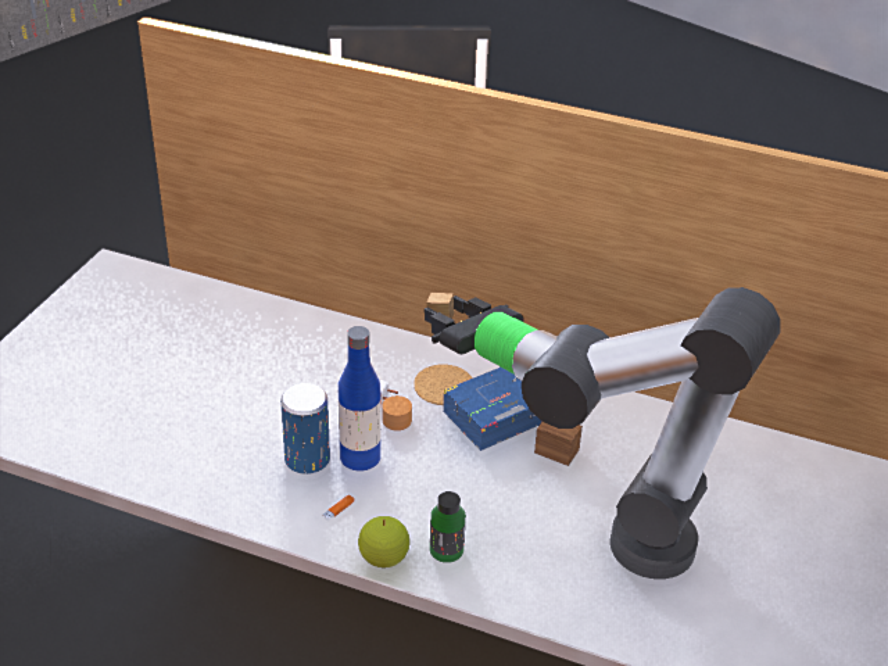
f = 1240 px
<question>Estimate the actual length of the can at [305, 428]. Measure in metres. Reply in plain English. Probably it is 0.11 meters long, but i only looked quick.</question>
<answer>The longest visible dimension of the can at [305, 428] is 0.13 meters.</answer>
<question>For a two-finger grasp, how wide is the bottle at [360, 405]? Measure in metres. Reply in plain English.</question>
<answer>The bottle at [360, 405] measures 0.06 meters across.</answer>
